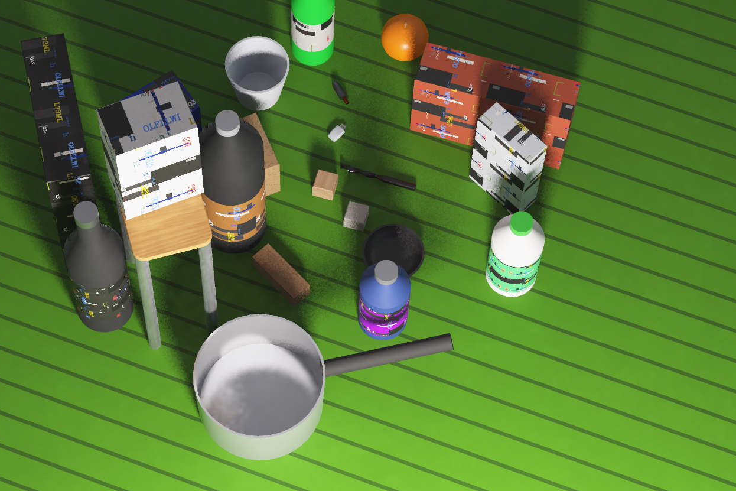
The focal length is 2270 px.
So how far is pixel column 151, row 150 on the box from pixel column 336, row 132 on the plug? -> 1.9 feet.
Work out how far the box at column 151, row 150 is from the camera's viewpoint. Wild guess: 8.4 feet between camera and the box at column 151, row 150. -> 8.6 feet.
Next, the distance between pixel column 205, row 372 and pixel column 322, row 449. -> 0.6 feet.
